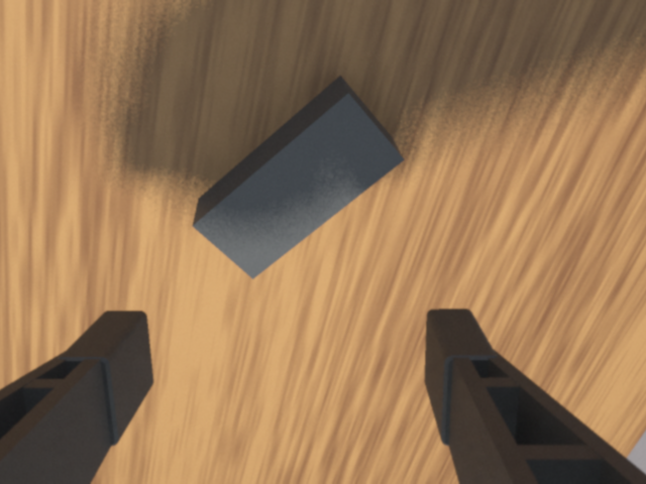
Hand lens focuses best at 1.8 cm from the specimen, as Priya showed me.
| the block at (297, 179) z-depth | 23.7 cm. |
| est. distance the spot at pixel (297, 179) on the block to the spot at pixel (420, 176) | 6.4 cm. |
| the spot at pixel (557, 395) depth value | 35 cm. |
